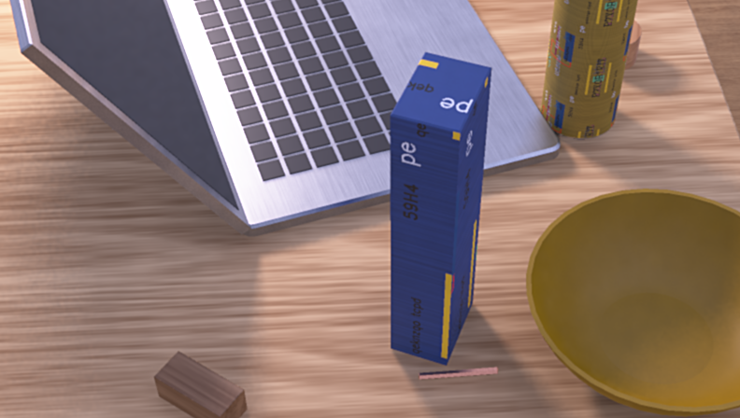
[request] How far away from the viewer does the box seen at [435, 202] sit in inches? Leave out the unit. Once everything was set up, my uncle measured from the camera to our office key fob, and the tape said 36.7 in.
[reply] 23.6
